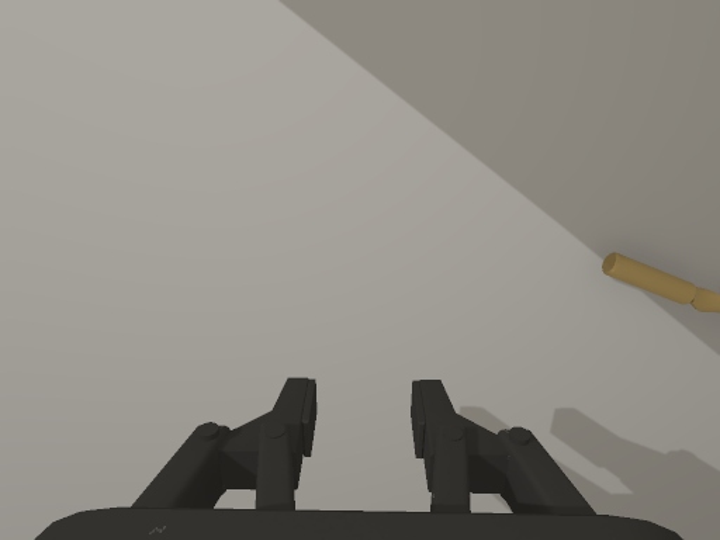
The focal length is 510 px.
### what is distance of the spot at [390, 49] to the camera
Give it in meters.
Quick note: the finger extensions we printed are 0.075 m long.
0.148

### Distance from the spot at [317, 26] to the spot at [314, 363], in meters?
0.115

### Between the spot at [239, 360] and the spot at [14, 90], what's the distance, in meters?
0.113

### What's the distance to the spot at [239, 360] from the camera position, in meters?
0.191

